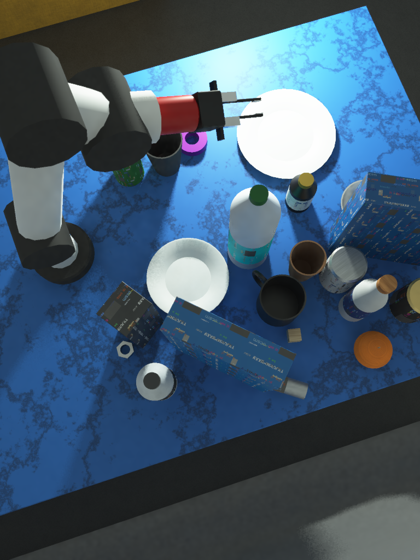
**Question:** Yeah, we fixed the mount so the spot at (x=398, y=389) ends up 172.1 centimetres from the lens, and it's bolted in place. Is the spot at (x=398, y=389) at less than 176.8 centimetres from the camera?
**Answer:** Yes

